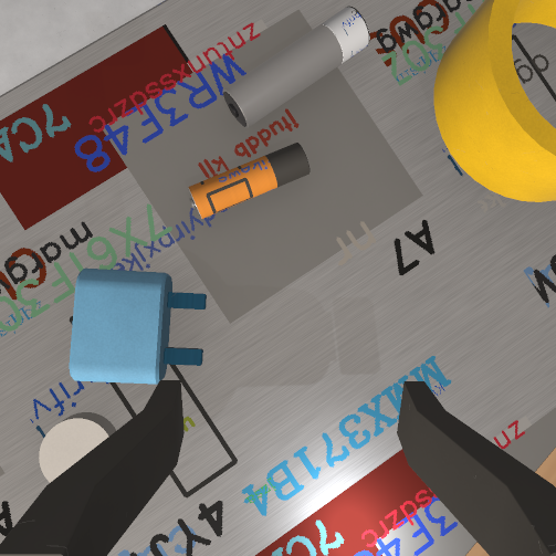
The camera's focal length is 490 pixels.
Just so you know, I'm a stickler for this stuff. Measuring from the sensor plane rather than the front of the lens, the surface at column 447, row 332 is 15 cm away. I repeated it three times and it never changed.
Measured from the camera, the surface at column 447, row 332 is 15 cm away.
